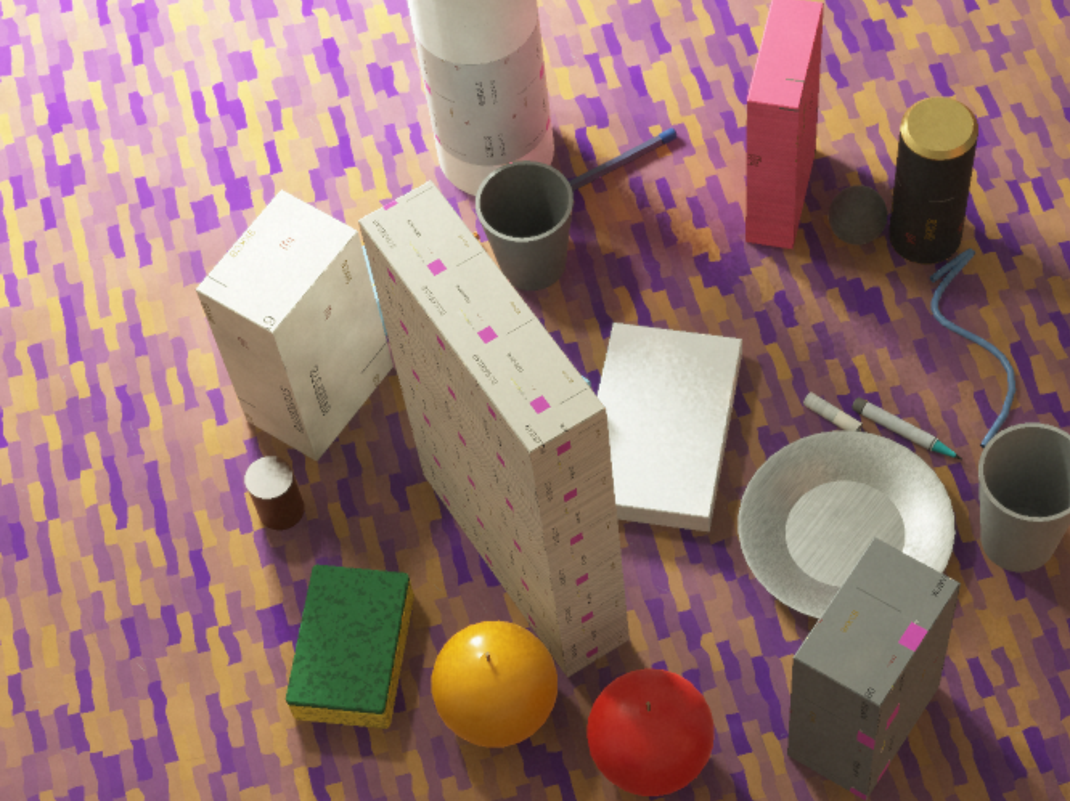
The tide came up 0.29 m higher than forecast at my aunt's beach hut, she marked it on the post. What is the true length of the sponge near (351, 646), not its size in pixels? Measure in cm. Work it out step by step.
Distance ≈ 149.0 cm
Endpoints: (335, 723), (364, 568)
Apparent size = √((364 - 335)² + (723 - 568)²) = 158 px
Focal length ≈ 2240 px
Physical size = distance × apparent size / focal length = 149.0 × 158 / 2240 = 10.5 cm
